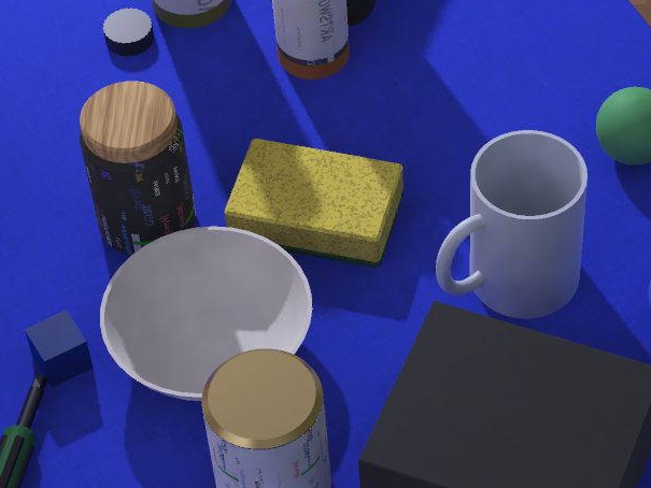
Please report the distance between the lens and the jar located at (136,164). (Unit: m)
1.4 metres.
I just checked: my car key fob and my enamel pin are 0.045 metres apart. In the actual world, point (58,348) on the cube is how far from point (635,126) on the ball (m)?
0.4 metres.
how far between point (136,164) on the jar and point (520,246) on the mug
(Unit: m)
0.3 metres.
